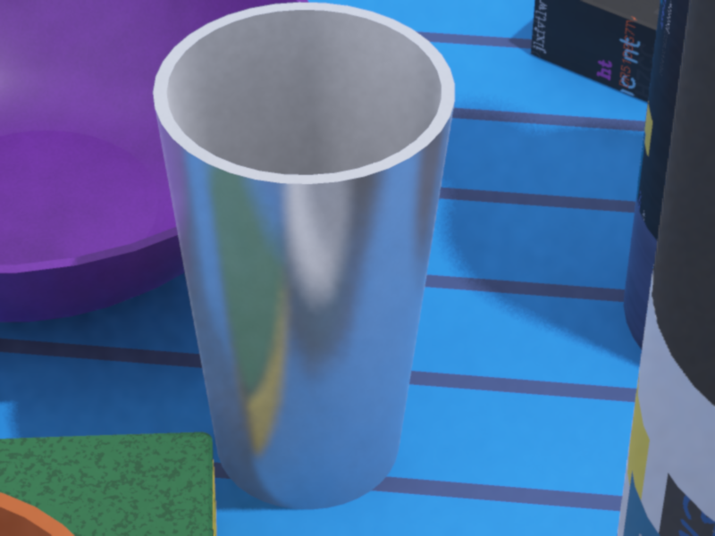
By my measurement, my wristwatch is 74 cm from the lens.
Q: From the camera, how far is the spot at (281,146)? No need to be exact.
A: 53 cm
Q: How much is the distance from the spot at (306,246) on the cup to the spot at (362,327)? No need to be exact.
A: 3 cm
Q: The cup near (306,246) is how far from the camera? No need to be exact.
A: 47 cm
